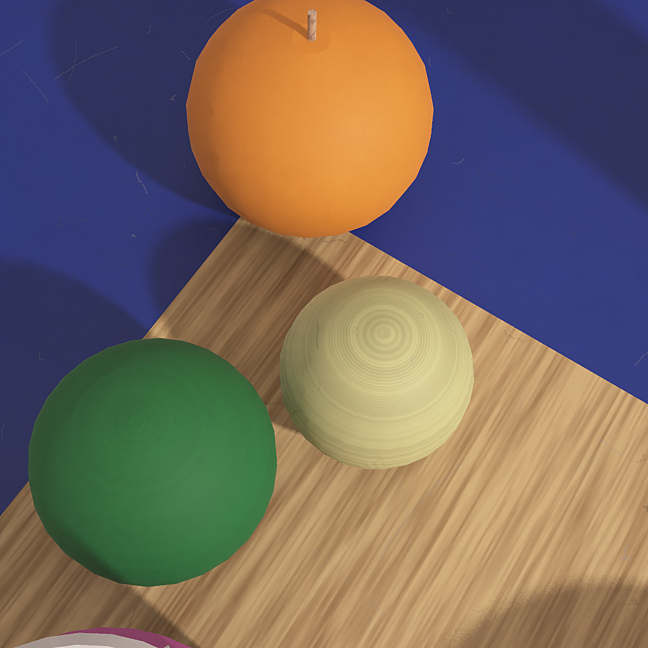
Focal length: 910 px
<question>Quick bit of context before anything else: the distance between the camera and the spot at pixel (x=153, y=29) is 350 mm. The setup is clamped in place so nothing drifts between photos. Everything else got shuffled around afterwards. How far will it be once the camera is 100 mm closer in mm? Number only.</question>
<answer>250</answer>
